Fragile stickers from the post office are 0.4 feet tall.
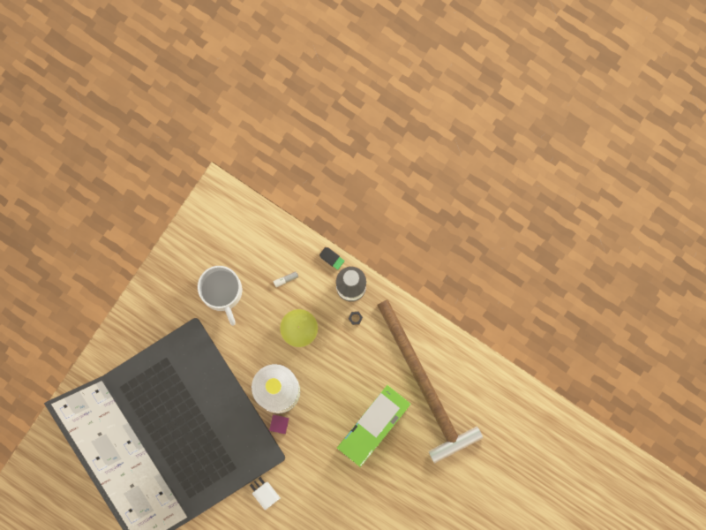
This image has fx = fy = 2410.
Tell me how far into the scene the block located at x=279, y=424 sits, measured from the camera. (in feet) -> 15.8 feet
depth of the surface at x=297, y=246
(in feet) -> 16 feet
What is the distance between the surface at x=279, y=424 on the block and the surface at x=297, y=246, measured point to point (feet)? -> 1.2 feet
